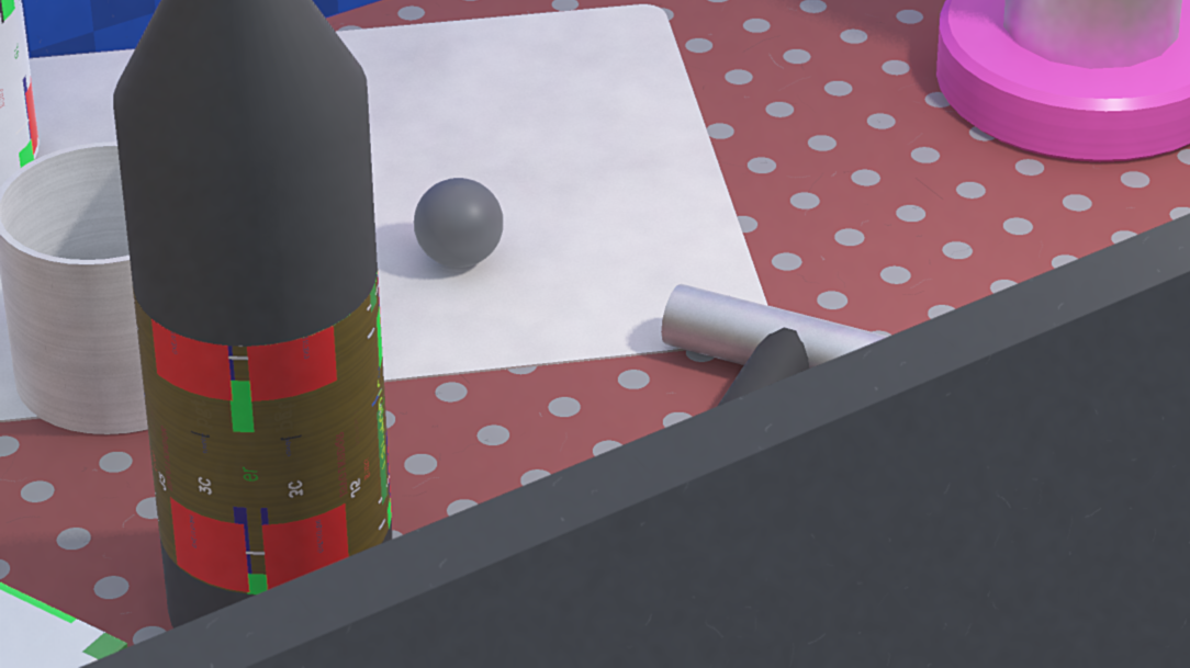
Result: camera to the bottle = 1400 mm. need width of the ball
50 mm
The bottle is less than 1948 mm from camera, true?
yes
